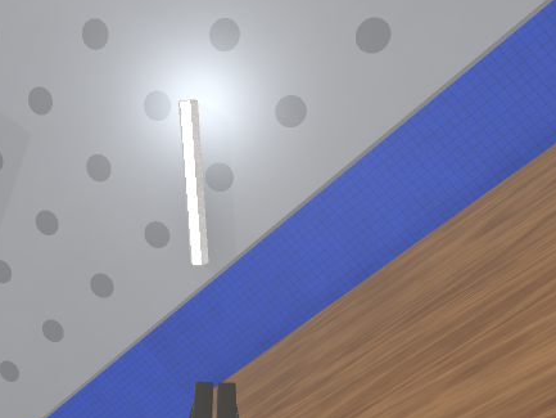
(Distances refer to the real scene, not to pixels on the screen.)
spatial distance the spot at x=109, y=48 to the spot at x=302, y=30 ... 9 centimeters
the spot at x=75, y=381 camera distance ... 26 centimeters
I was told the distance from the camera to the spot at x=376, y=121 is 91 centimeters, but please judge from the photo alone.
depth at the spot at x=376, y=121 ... 21 centimeters
